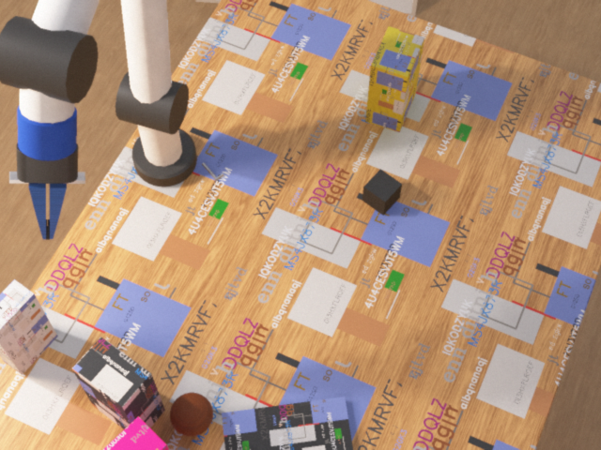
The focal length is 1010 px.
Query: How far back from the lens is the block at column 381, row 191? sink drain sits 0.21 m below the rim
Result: The depth is 1.73 m.
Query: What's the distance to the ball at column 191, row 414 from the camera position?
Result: I'd estimate 1.52 m.
